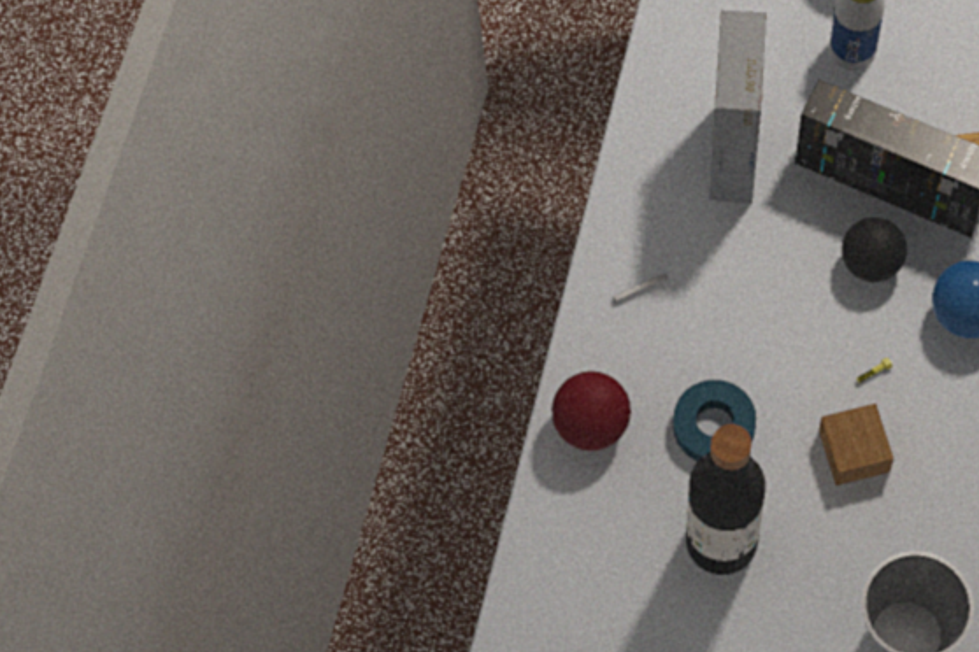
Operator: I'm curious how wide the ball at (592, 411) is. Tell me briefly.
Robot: 0.06 m, roughly.
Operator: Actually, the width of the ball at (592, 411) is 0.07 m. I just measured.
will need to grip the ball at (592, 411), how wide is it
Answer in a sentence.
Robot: I'll go with the given 0.07 m.
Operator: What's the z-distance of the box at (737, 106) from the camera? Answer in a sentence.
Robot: That's 2.15 m.
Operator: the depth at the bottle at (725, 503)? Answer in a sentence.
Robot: The depth is 2.01 m.
